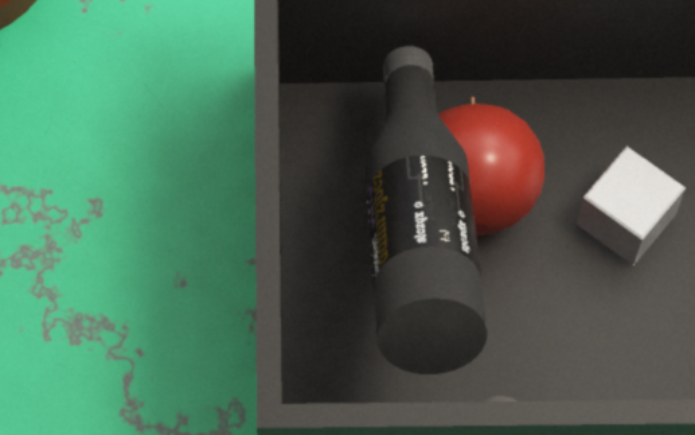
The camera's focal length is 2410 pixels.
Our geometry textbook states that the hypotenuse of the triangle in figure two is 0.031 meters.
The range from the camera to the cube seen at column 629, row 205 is 1.5 meters.
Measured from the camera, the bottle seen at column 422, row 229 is 1.3 meters away.
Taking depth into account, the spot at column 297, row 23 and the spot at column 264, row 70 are 0.1 meters apart.
